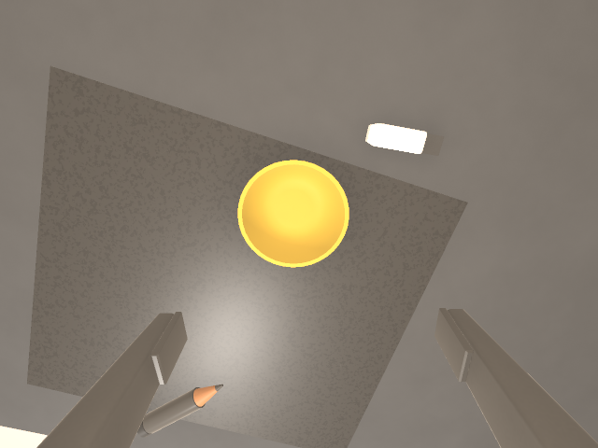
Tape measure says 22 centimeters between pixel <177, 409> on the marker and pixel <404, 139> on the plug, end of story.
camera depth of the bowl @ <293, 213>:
17.7 centimeters
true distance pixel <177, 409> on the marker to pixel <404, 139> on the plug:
22 centimeters
